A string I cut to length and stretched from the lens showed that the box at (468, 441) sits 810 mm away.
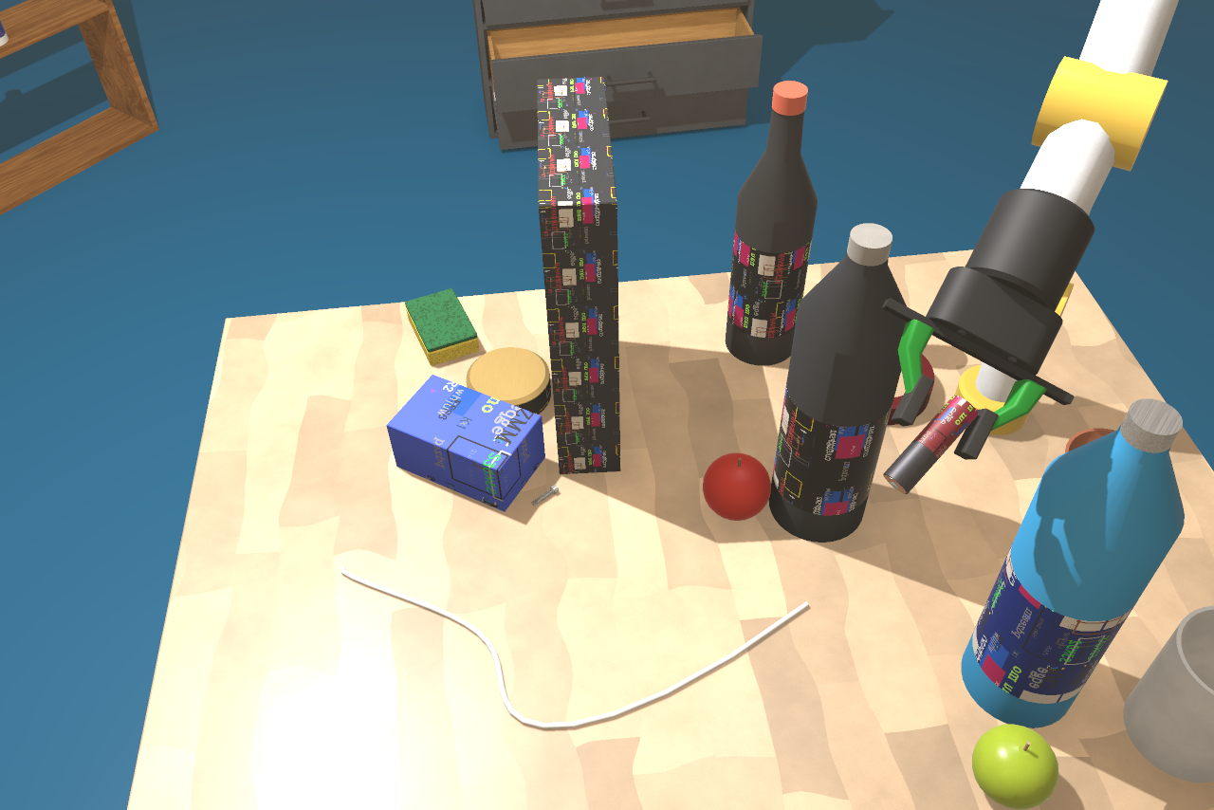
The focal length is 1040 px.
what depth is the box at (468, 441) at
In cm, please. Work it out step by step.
Depth = 81.0 cm (from the question)
Answer: 81.0 cm
